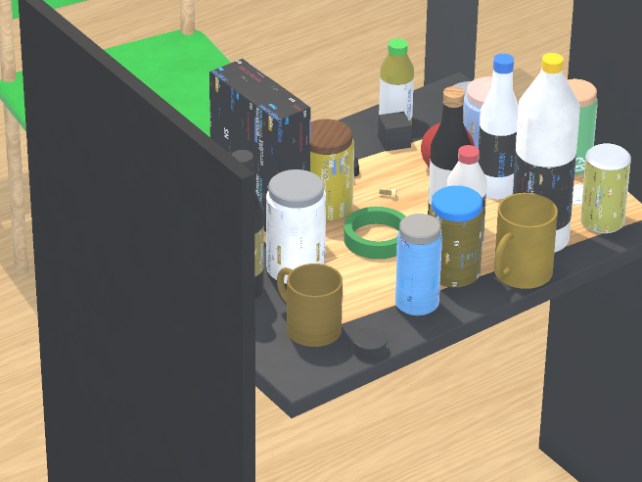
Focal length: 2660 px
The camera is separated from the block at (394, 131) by 409 cm.
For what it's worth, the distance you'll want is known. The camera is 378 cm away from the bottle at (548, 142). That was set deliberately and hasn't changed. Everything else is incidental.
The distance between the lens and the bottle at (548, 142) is 378 cm.
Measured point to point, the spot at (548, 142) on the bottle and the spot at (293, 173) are 37 cm apart.
